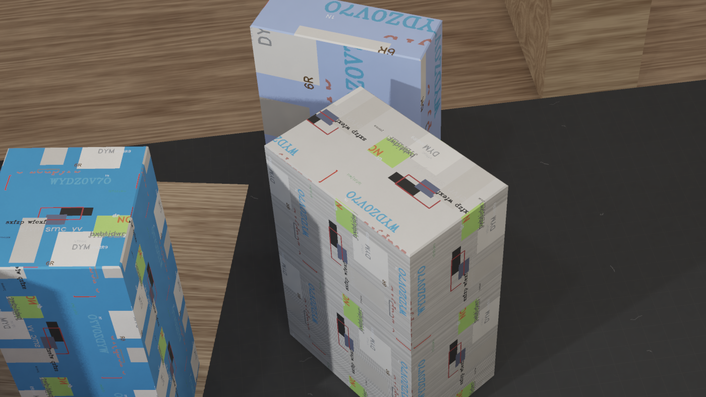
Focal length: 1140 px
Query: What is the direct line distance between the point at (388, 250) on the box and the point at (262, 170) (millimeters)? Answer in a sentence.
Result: The vector from the point at (388, 250) on the box to the point at (262, 170) has a length of 272 millimetres.
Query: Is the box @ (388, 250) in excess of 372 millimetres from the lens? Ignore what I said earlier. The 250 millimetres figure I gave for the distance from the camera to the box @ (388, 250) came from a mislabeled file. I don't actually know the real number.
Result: yep
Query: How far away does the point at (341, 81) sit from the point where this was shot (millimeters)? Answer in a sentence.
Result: Relative to the camera, the point at (341, 81) sits at a depth of 635 millimetres.
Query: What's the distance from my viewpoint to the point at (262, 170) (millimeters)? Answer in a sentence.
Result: Relative to the camera, the point at (262, 170) sits at a depth of 787 millimetres.
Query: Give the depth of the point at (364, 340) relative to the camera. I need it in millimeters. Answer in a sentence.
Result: The camera is separated from the point at (364, 340) by 604 millimetres.
